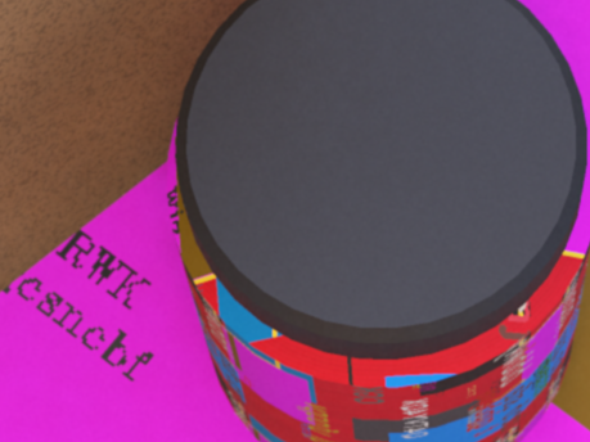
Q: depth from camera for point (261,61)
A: About 48.4cm
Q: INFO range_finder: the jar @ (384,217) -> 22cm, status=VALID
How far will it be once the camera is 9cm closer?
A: 13cm
